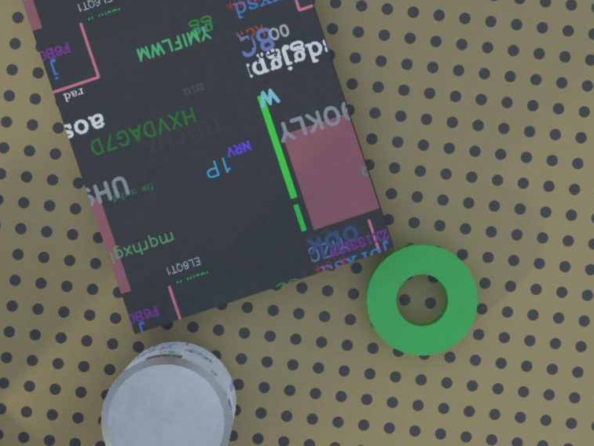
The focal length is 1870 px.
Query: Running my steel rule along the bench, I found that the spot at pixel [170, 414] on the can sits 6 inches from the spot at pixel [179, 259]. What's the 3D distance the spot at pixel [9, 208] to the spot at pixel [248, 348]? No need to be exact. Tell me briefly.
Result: It comes to 9 inches.
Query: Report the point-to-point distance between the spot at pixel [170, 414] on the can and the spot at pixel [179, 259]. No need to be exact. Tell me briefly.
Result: It comes to 6 inches.
